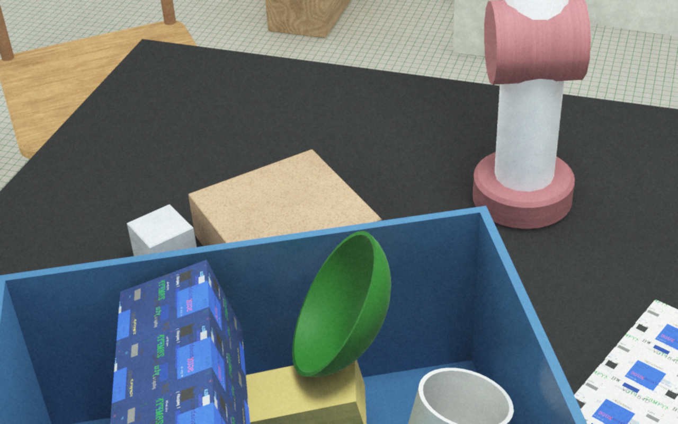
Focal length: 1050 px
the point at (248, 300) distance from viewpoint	0.837m.
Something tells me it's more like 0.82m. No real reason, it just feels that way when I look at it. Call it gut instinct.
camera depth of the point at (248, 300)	0.837m.
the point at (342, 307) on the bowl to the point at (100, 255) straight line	0.364m.
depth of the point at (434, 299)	0.872m.
